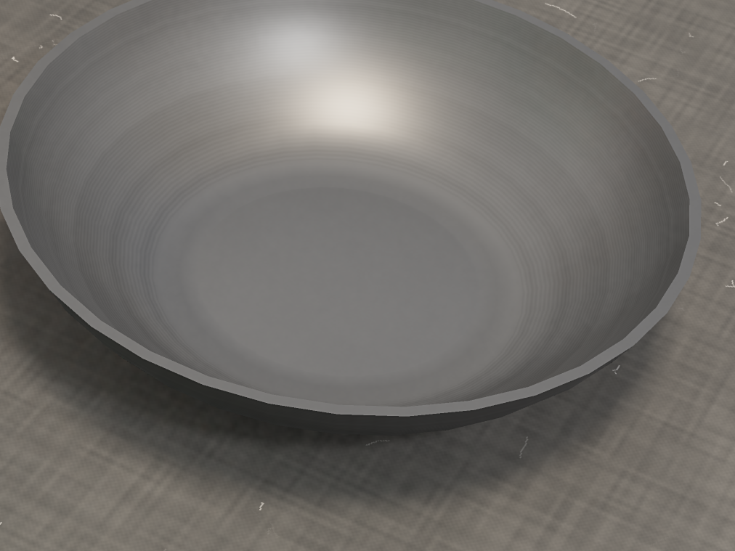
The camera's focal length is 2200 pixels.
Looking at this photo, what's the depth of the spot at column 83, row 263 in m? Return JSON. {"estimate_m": 0.55}
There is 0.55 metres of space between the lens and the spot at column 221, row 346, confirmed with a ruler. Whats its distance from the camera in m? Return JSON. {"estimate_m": 0.55}
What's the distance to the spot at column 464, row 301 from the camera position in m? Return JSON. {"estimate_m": 0.57}
